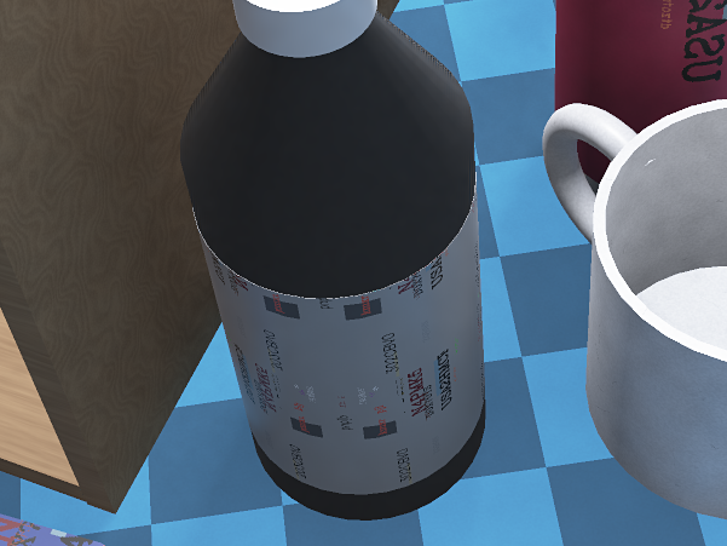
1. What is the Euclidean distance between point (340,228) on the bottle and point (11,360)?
0.169 m
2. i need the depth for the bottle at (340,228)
0.353 m
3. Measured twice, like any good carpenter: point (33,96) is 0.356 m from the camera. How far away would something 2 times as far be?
0.712 m
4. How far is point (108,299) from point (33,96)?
0.079 m
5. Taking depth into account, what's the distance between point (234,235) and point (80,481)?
0.123 m
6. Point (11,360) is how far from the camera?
0.486 m
